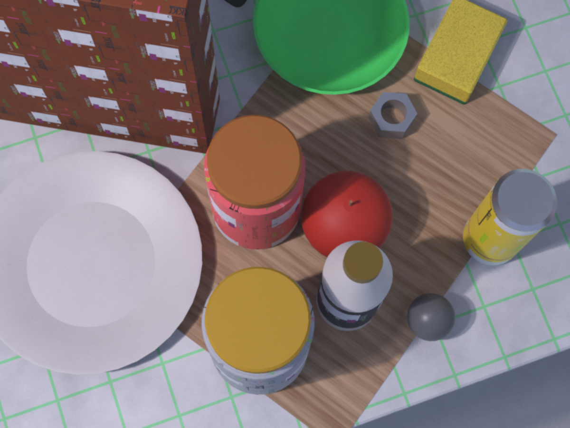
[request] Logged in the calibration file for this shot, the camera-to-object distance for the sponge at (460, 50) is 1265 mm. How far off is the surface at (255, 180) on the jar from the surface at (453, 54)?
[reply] 357 mm
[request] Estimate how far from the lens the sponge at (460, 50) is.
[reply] 1265 mm
